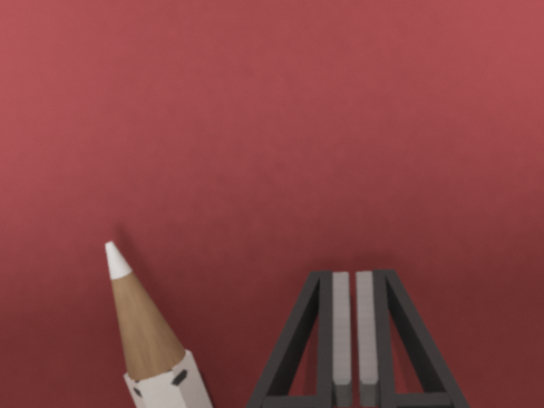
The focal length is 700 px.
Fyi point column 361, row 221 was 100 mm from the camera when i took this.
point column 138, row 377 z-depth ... 94 mm.
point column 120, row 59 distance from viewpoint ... 93 mm.
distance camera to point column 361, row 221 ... 100 mm.
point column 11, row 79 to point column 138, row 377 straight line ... 42 mm.
